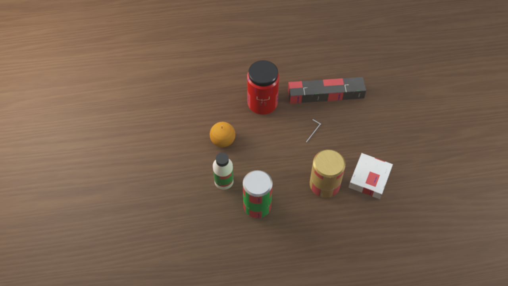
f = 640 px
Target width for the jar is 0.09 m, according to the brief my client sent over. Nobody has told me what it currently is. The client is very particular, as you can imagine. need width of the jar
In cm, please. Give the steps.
Distance from the camera ≈ 157.2 cm
Endpoints: (247, 87), (278, 87)
Apparent size = 278 - 247 = 31 px
Actual size = distance from the camera × apparent size / focal length = 157.2 × 31 / 640 = 7.6 cm
